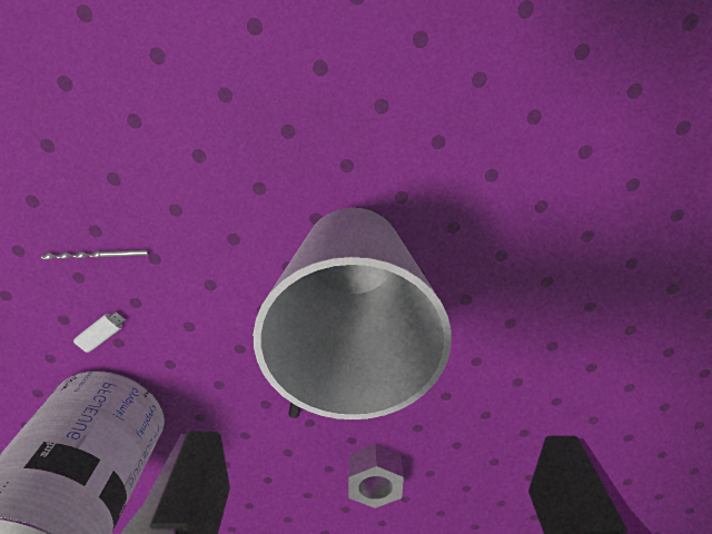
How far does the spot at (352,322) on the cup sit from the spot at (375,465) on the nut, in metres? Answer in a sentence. I'd say 0.127 m.
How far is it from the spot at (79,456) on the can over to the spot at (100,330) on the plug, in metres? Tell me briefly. Roughly 0.073 m in a straight line.
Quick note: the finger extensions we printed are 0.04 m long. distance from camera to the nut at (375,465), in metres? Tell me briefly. Somewhere near 0.314 m.
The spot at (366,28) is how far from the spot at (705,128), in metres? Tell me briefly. Close to 0.18 m.
